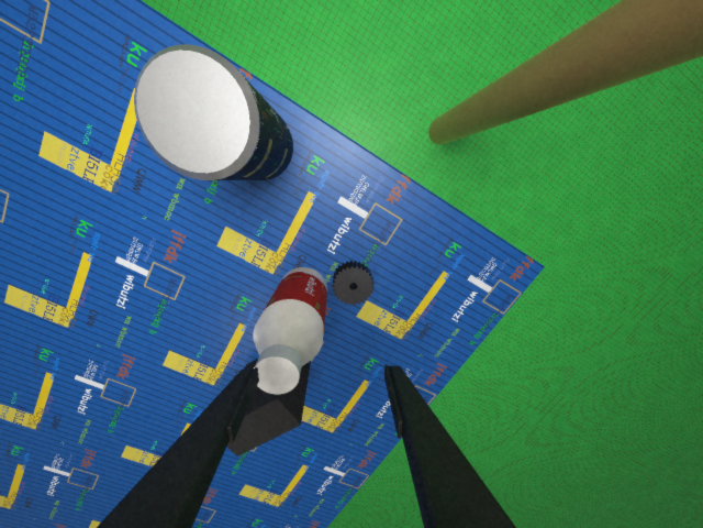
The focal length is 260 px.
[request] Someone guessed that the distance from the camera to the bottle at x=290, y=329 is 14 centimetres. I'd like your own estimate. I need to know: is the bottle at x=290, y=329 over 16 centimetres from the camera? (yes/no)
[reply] Yes.
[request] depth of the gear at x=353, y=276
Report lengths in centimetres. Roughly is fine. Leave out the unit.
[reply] 28
